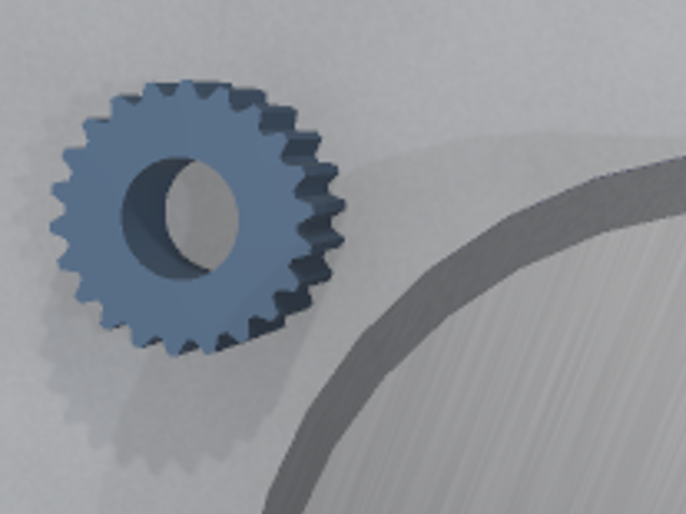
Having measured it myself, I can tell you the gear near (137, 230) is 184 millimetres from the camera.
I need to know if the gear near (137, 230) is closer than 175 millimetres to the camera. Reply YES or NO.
NO
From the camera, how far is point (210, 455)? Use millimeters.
192 millimetres
